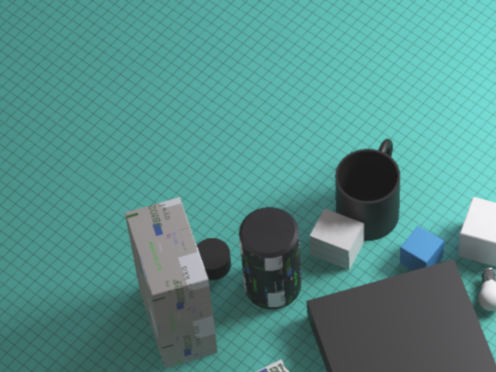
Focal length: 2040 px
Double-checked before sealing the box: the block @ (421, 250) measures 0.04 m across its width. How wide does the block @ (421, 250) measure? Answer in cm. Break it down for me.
Physical size = 4.0 cm (your figure)
So the width is 4.0 cm.
